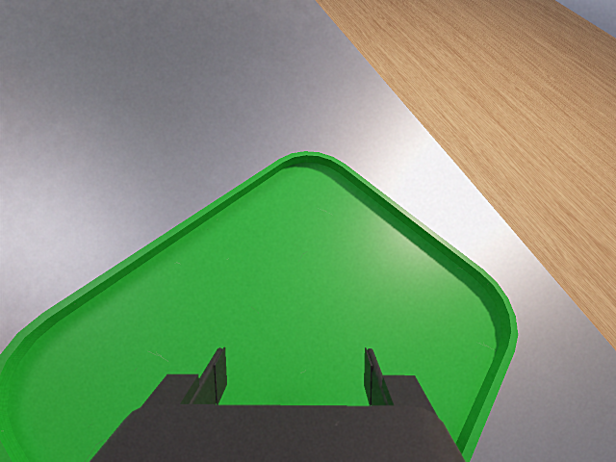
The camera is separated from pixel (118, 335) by 18.5 cm.
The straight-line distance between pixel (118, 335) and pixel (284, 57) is 38.8 cm.
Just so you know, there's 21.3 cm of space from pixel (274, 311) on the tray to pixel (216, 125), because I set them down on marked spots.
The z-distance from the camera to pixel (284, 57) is 38.9 cm.
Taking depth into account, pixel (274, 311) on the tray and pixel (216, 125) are 21.3 cm apart.
